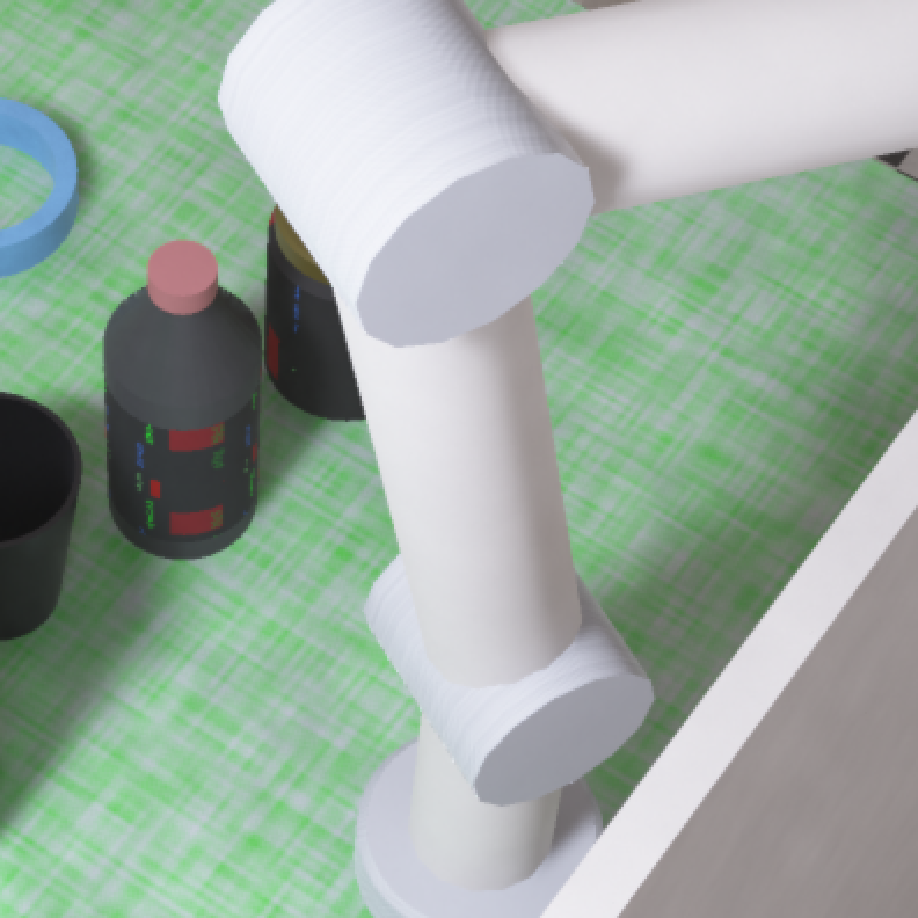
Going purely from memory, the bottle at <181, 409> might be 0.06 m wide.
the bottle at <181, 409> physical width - 0.07 m
